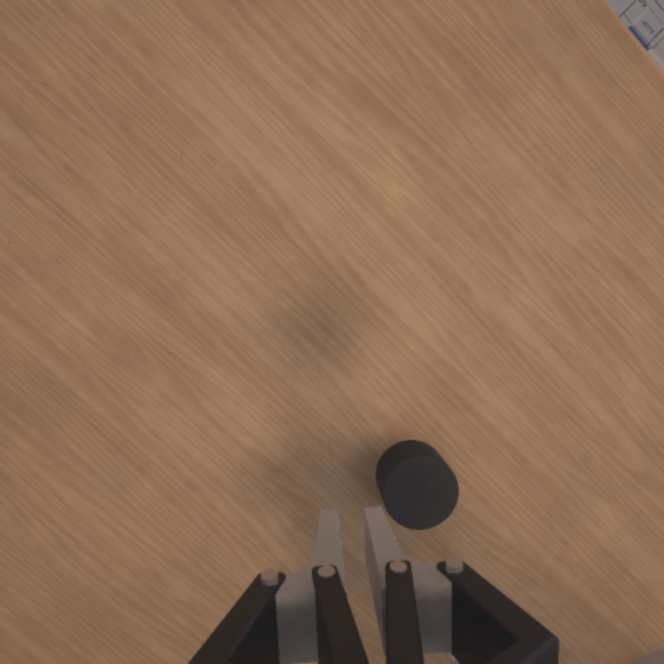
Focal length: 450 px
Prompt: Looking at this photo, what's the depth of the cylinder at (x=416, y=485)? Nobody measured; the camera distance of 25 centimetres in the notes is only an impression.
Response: About 26.5 centimetres

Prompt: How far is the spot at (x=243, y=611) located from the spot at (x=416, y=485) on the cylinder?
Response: About 17.4 centimetres

